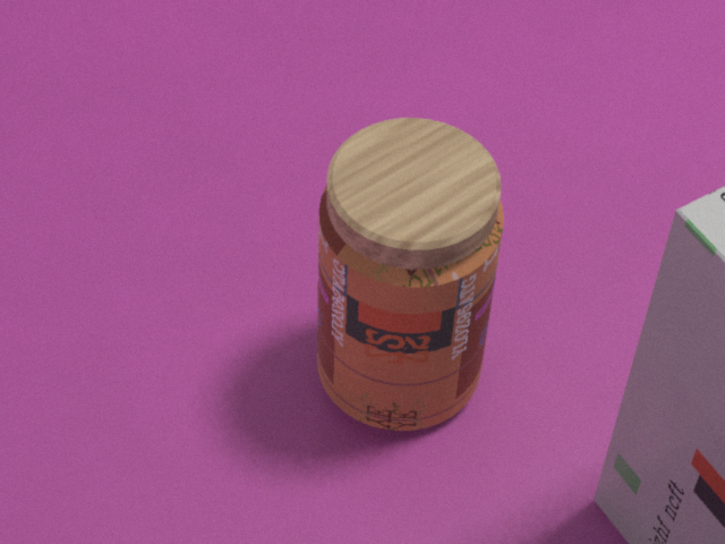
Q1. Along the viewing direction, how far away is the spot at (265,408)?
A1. 66.9 centimeters

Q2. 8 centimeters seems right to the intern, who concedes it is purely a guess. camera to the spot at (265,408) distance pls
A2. 66.9 centimeters

